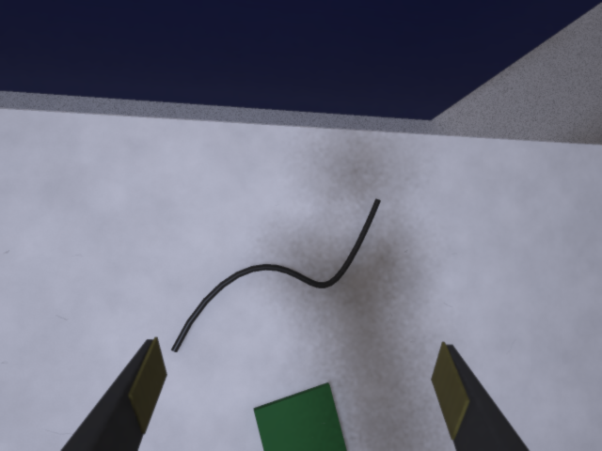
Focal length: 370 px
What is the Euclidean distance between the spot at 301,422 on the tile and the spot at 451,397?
approx. 0.309 m
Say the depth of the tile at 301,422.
approx. 0.369 m
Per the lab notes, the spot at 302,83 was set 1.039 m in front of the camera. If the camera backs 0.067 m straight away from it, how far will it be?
1.106 m
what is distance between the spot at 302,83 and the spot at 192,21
approx. 0.357 m
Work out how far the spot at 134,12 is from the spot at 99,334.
approx. 0.671 m
